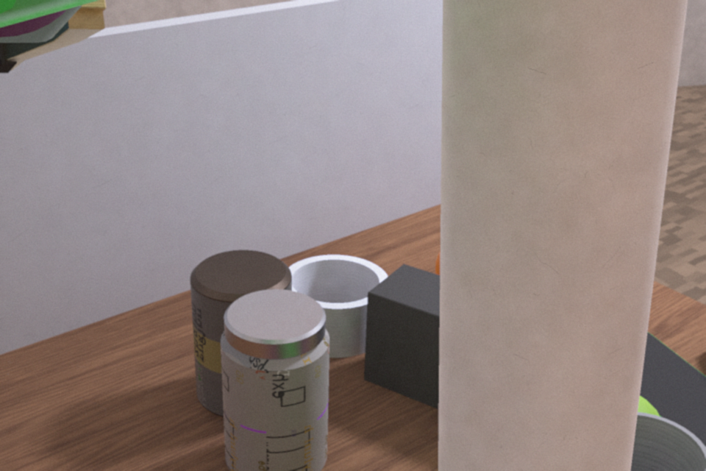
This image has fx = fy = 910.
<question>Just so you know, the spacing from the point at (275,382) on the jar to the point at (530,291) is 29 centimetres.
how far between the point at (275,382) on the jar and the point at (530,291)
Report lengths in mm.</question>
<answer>290 mm</answer>
